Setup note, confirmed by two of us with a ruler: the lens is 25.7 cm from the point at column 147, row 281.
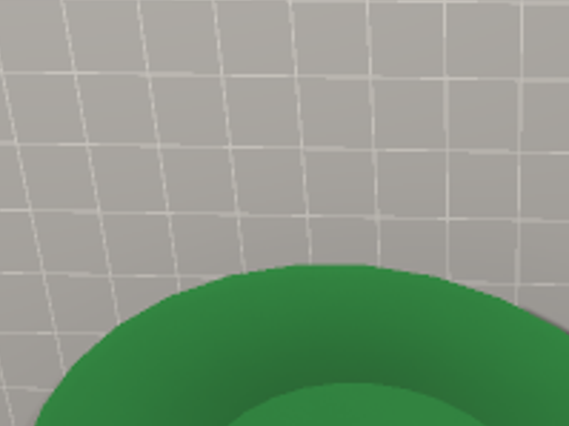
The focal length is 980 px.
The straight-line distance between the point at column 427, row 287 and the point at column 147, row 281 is 7.5 cm.
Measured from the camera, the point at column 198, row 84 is 23.4 cm away.
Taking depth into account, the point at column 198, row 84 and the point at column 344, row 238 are 4.9 cm apart.
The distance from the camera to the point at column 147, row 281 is 25.7 cm.
